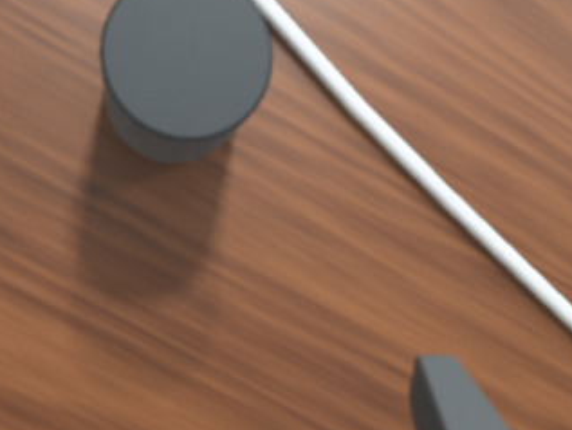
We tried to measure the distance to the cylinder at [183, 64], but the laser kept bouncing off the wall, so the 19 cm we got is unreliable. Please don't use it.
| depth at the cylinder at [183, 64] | 15 cm |
